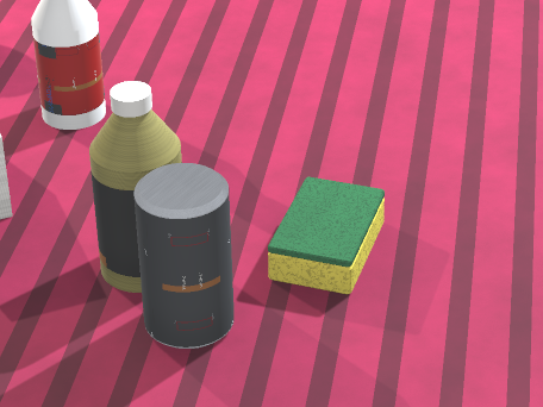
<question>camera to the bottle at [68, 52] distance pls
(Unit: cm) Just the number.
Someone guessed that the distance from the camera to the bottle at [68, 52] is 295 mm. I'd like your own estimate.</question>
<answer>127.7</answer>
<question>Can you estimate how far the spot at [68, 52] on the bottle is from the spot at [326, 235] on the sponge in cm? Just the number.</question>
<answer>30.5</answer>
